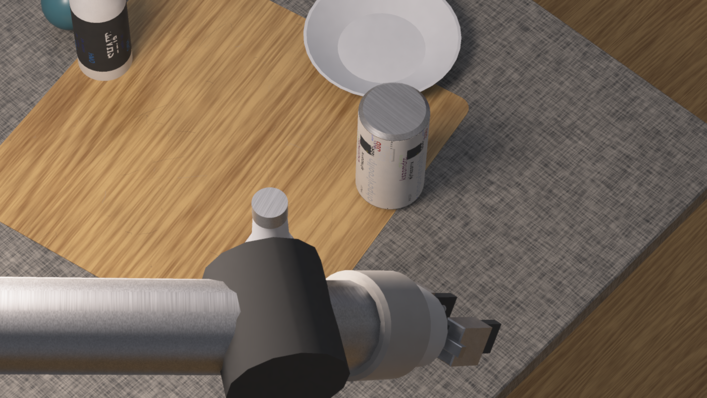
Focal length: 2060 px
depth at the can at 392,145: 188 cm
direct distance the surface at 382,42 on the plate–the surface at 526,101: 16 cm
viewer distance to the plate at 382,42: 208 cm
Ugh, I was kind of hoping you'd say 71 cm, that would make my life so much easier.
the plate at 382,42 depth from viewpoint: 208 cm
